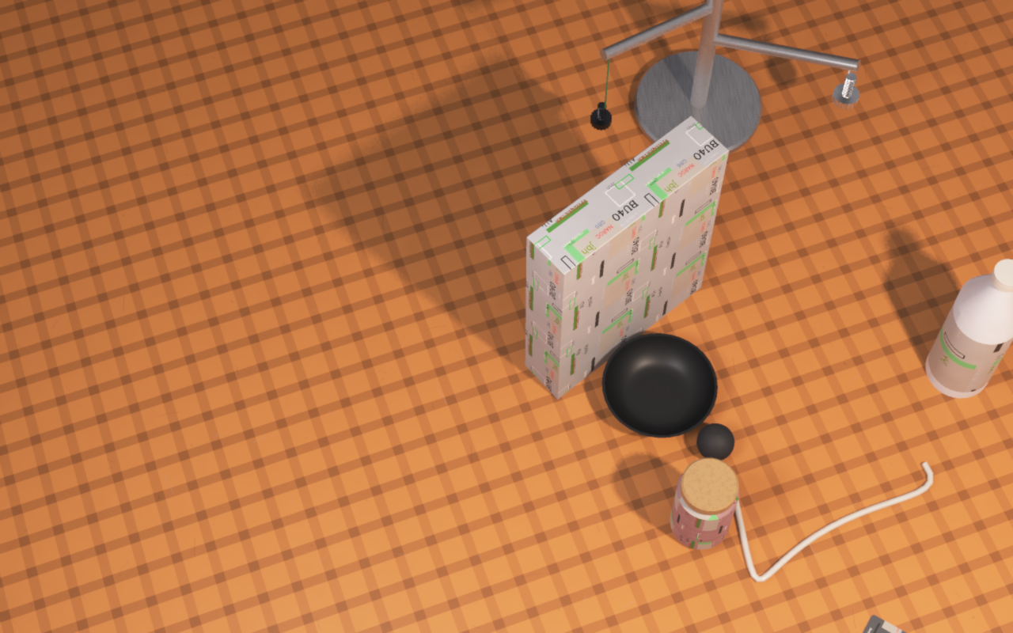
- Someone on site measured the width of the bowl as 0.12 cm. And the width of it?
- Roughly 0.12 metres. The 0.12 cm figure must have the wrong number or unit.
